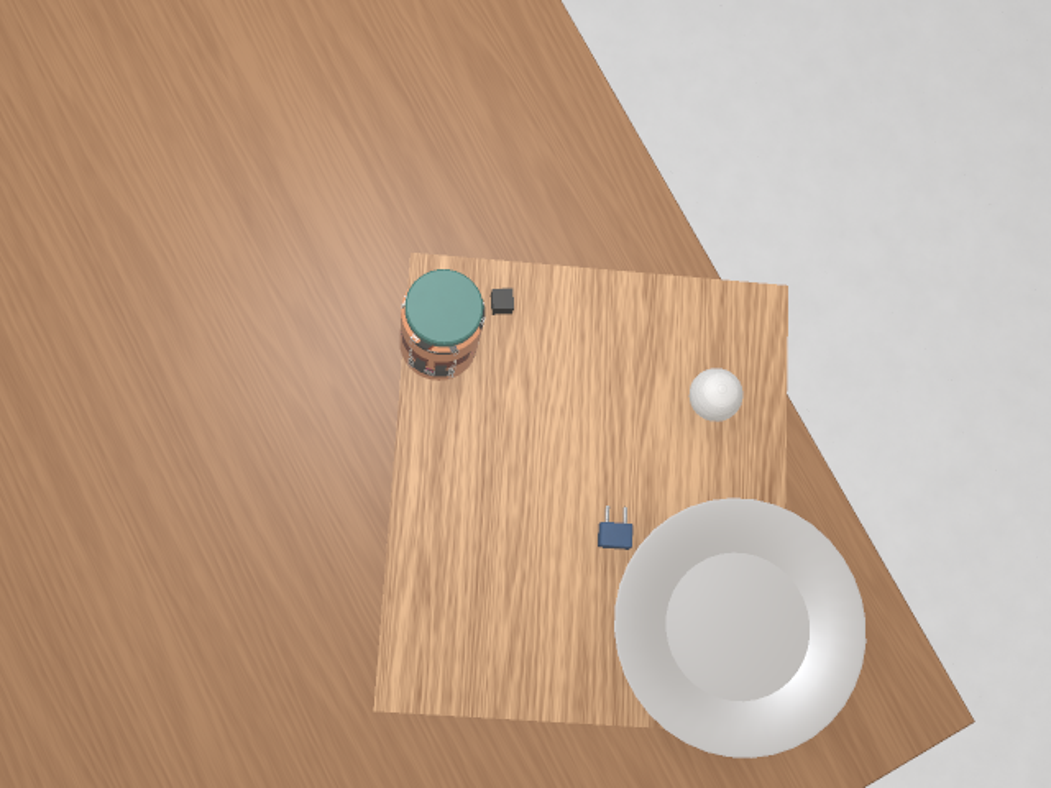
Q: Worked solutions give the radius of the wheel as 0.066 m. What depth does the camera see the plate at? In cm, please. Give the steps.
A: Real size ~ 26.4 cm
Edge pixels: (649, 537), (832, 720)
Apparent size = sqrt((832 - 649)**2 + (720 - 537)**2) = 259 px
Focal length ~ 1400 px
Distance = focal length * real size / apparent size = 1400 * 26.4 / 259 = 142.7 cm
